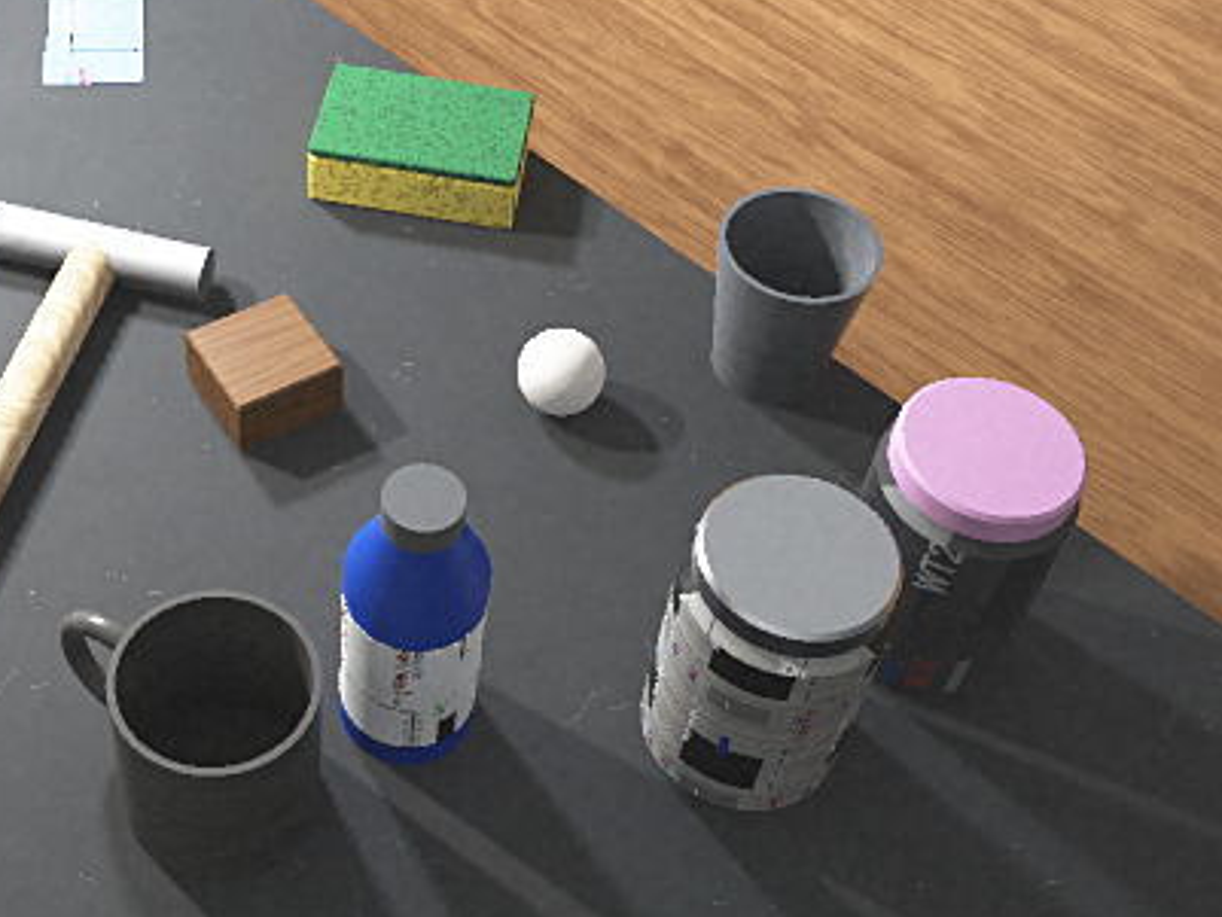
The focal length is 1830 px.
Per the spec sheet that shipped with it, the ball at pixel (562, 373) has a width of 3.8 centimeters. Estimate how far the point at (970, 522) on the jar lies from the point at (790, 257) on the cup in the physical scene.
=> 21.6 centimeters.
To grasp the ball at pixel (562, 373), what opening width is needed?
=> 3.8 centimeters.
